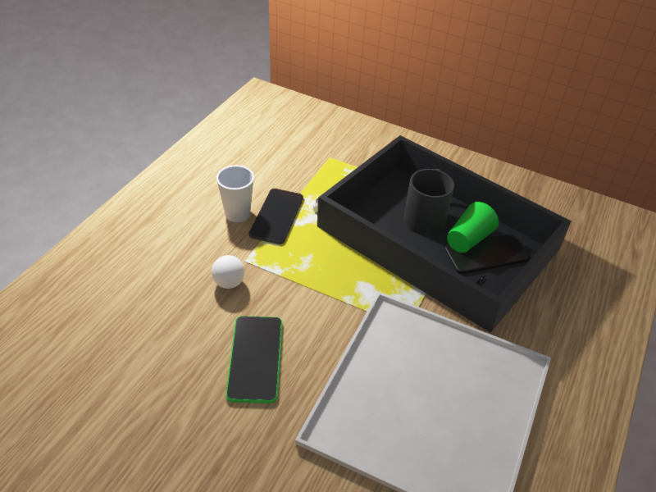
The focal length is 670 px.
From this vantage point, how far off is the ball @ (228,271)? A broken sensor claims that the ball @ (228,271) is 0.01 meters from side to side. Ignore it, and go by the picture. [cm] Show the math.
Actual span ≈ 5.5 cm
Opposite edges: (211, 272), (244, 272)
Span in pixels = 244 - 211 = 33 px
Distance = focal length · actual span / span in pixels = 670 · 5.5 / 33 = 111.7 cm
